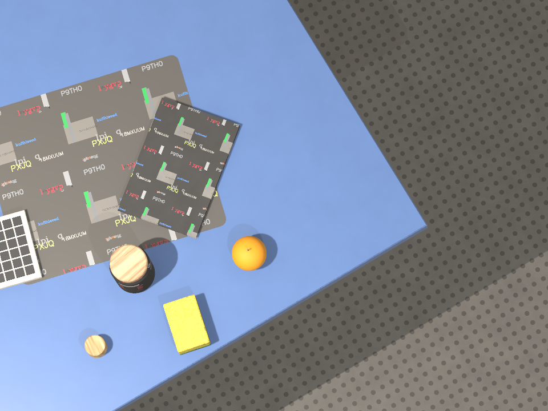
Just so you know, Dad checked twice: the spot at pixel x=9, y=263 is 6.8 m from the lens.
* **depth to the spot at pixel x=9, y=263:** 6.8 m
